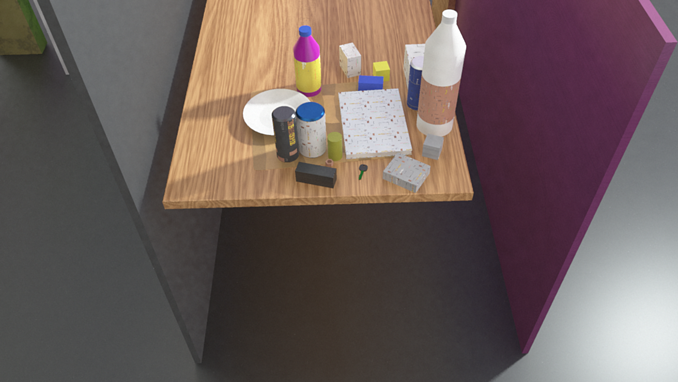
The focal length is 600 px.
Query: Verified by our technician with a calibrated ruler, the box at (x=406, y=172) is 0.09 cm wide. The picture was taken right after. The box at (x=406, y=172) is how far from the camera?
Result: 1.35 meters
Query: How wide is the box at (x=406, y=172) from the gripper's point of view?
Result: Roughly 0.09 meters. The 0.09 cm figure must have the wrong number or unit.
